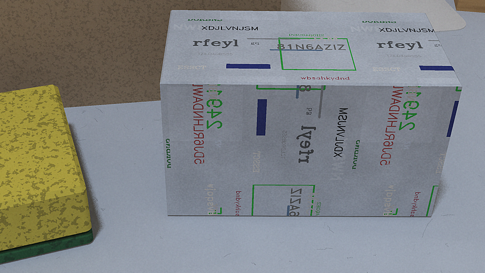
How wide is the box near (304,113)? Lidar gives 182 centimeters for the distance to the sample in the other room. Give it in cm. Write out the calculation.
Distance from the camera ~ 28.7 cm
Edges: (161, 112), (455, 114)
Span in pixels = sqrt((455 - 161)**2 + (114 - 112)**2) = 294 px
Focal length ~ 700 px
Physical span = distance from the camera * span in pixels / focal length = 28.7 * 294 / 700 = 12.1 cm
